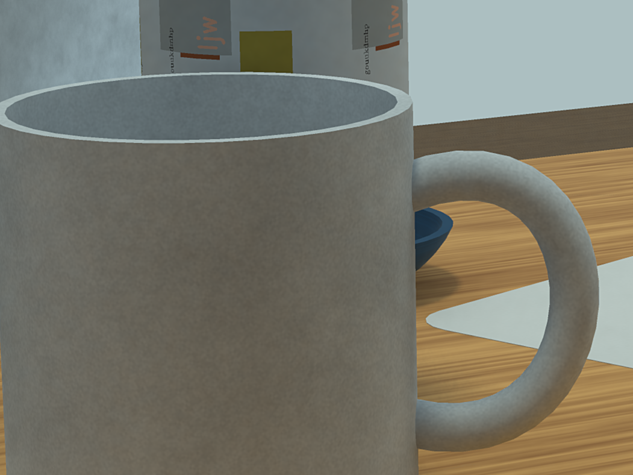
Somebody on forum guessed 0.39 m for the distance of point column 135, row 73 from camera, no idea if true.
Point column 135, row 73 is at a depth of 5.87 m.
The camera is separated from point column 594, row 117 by 5.72 m.
